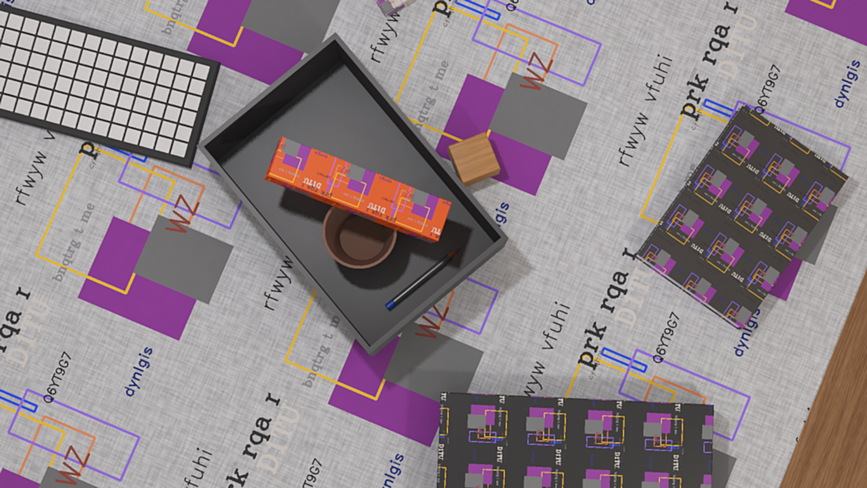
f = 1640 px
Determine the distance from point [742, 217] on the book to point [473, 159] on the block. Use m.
0.32 m
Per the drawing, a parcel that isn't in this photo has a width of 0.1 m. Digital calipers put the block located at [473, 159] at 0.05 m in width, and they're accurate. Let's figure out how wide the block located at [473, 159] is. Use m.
0.05 m
